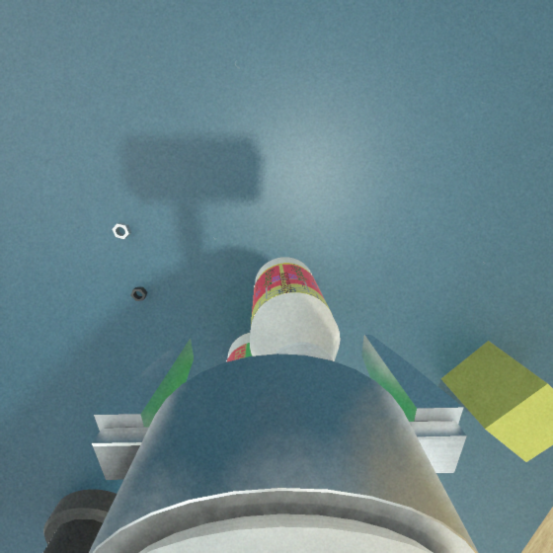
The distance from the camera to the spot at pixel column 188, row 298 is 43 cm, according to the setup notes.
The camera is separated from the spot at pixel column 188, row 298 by 43 cm.
